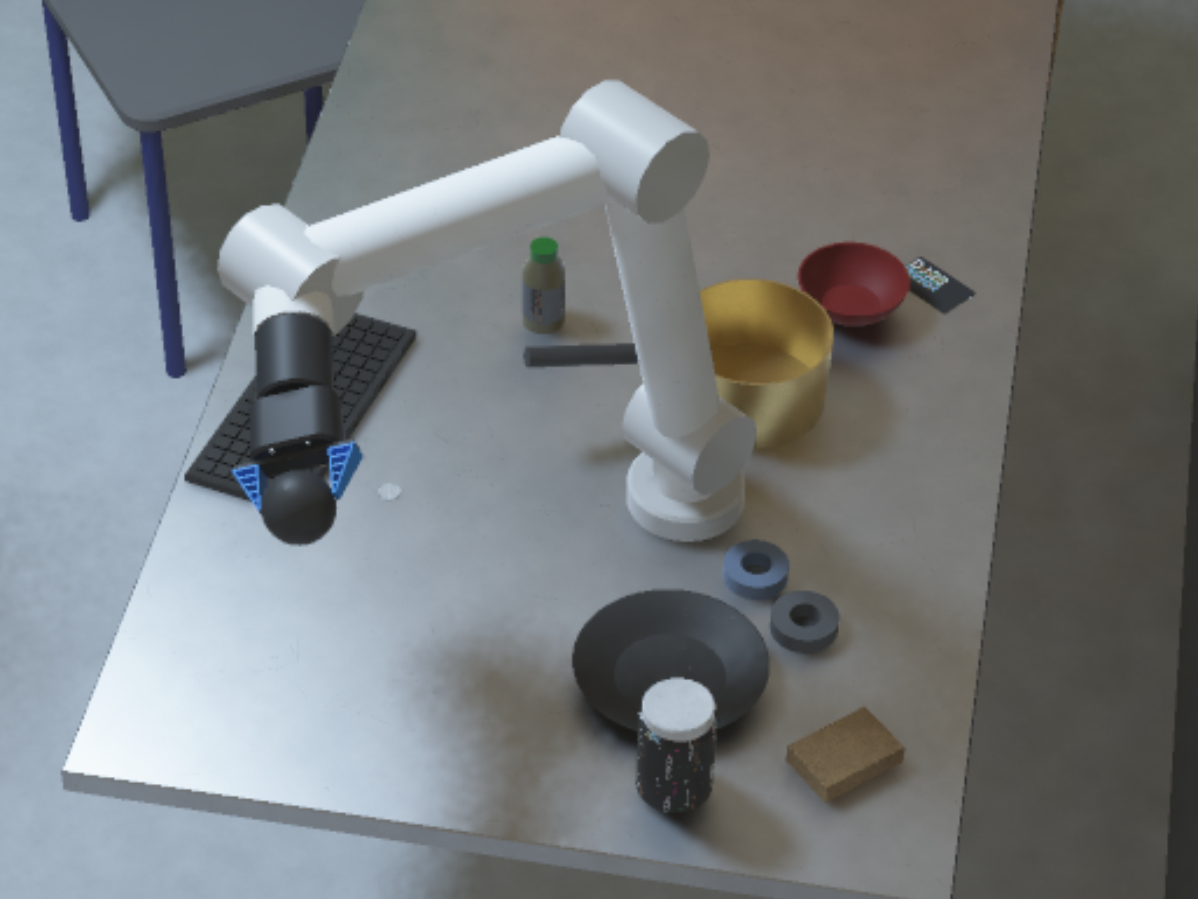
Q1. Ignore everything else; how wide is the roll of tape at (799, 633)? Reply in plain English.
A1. Approximately 0.07 metres.

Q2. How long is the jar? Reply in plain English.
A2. It comes to about 0.13 metres.

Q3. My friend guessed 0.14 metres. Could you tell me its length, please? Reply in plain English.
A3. 0.13 metres, roughly.

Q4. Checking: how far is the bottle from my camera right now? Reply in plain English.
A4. That's 3.27 metres.

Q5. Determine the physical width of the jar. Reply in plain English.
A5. Roughly 0.07 metres.

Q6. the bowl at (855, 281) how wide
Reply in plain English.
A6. I'd say 0.11 metres.

